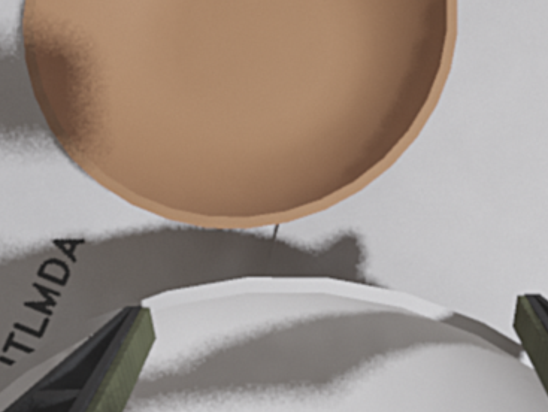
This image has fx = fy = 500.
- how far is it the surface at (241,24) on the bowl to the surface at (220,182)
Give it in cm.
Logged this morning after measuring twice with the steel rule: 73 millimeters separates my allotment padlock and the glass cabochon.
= 5.3
